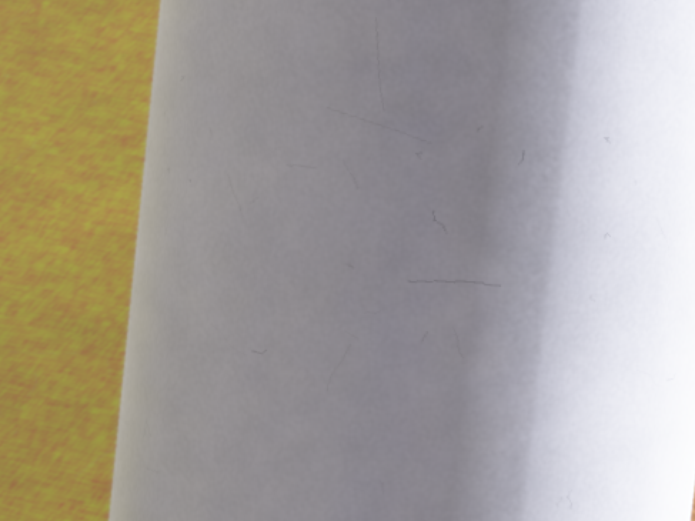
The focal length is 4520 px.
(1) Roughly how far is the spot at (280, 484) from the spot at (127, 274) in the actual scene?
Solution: 2415 millimeters
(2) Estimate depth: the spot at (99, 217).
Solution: 3105 millimeters
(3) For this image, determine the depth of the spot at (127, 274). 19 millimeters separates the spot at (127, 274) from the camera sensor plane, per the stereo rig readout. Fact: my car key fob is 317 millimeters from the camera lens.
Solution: It looks closer to 3027 millimeters, so I'd double-check that 19 millimeters.
